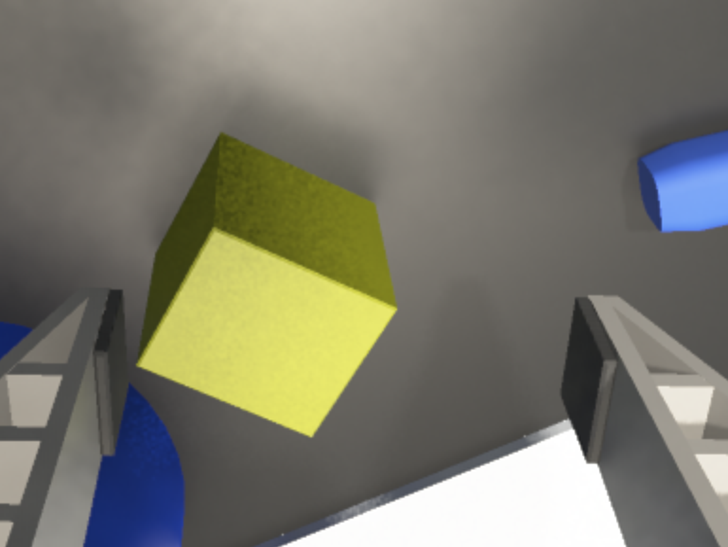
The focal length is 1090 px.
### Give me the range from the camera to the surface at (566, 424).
23 cm, roughly.

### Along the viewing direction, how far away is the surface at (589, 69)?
Maybe 19.2 cm.

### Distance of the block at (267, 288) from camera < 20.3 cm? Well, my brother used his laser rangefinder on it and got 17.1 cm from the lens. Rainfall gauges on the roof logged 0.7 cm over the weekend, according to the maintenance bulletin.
Yep.

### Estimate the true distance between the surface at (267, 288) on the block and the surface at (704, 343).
It comes to 10.2 cm.

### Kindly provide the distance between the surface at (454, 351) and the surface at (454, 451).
It comes to 2.6 cm.

